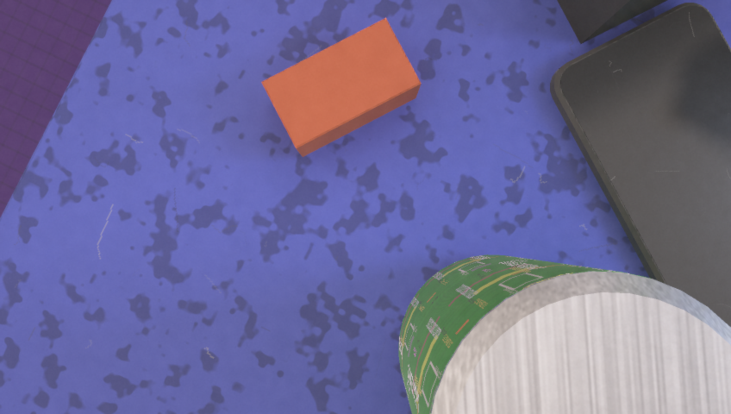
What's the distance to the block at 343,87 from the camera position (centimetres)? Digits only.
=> 20.3
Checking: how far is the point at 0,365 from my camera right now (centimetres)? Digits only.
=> 22
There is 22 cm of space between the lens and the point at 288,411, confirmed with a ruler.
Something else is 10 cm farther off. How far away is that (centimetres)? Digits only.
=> 32
